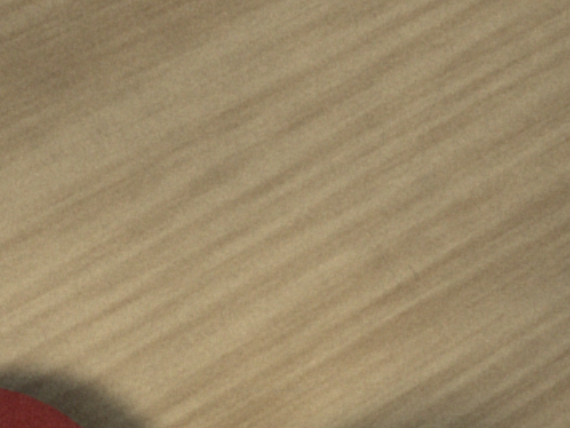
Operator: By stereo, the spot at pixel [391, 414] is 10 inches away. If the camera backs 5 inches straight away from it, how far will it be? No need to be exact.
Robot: 15 inches.
